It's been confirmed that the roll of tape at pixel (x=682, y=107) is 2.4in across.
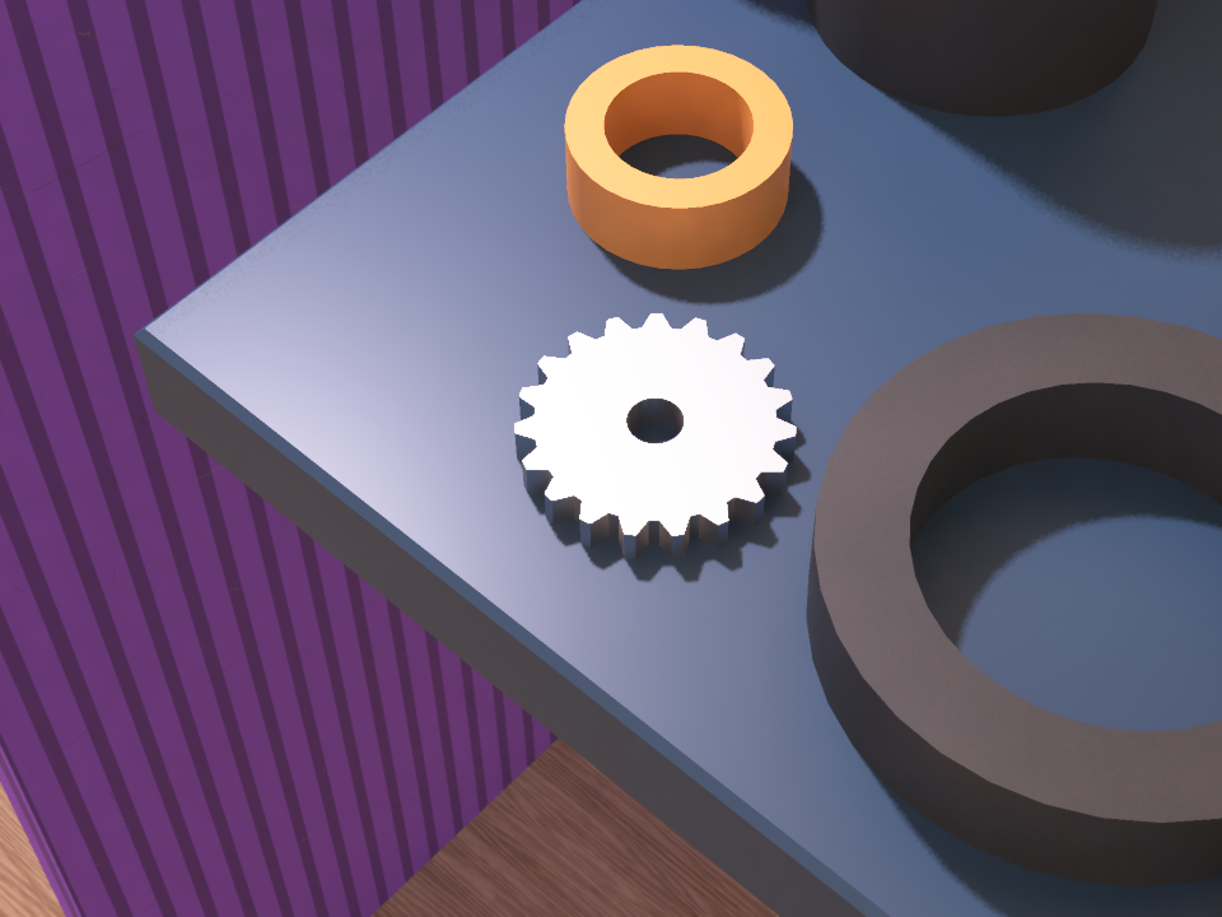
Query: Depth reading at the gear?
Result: about 22.1in
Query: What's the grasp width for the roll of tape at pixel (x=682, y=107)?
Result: 2.4in
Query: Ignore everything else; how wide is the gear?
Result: about 2.8in
